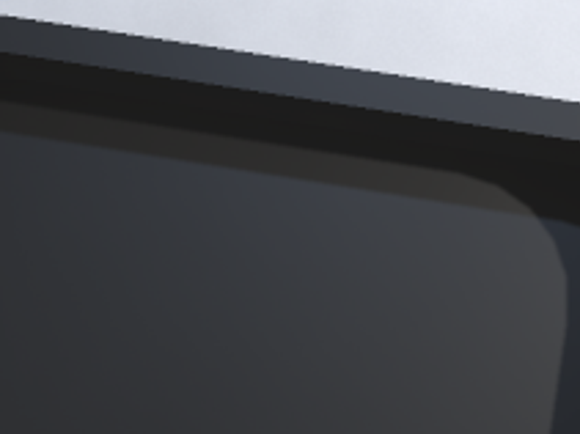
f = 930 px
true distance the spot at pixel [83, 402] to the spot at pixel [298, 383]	0.05 meters
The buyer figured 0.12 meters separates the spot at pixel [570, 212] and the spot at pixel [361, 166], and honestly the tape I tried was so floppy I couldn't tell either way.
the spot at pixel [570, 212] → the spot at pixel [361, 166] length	0.05 meters
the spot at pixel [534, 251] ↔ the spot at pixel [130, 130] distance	0.09 meters
